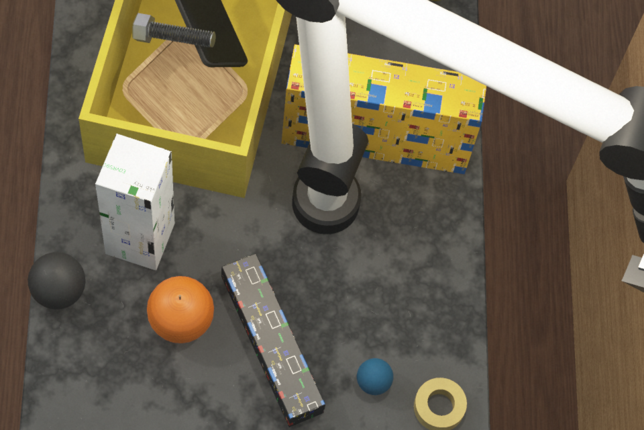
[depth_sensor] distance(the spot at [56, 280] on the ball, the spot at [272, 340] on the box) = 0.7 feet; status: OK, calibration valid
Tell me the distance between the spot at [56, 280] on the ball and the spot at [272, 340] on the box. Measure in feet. Measured in 3D, the distance from the spot at [56, 280] on the ball to the spot at [272, 340] on the box is 0.7 feet.
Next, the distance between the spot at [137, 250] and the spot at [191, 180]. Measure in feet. A straight line from the spot at [137, 250] to the spot at [191, 180] would be 0.3 feet long.
